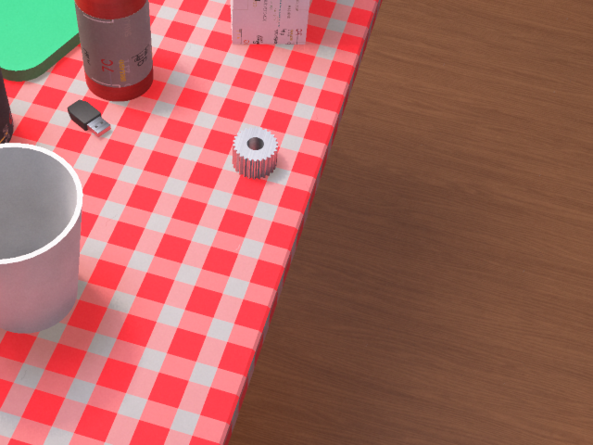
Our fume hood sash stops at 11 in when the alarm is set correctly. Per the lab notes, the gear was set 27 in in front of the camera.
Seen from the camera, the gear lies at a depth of 27 in.
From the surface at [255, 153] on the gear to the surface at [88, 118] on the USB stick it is 5 in.
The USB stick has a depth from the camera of 28 in.
